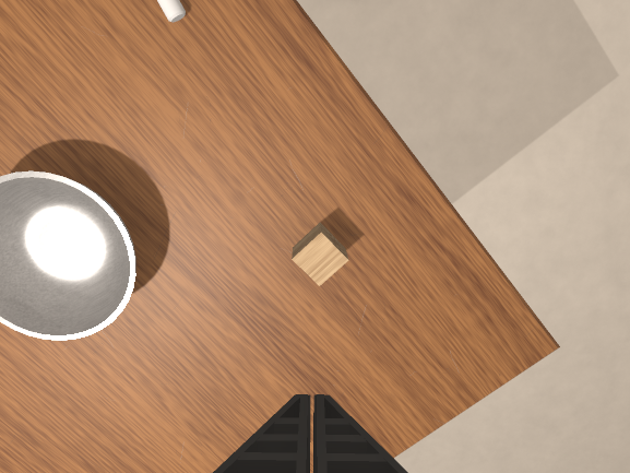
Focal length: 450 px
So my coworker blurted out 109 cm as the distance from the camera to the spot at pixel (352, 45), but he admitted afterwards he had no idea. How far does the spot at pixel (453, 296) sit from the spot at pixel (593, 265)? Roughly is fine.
The vector from the spot at pixel (593, 265) to the spot at pixel (453, 296) has a length of 99 cm.
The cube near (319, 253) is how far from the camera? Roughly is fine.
The cube near (319, 253) sits 25 cm from the camera.
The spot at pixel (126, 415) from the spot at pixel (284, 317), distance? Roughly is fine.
Between the spot at pixel (126, 415) and the spot at pixel (284, 317), the distance is 13 cm.
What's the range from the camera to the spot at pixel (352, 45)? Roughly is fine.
The spot at pixel (352, 45) sits 94 cm from the camera.
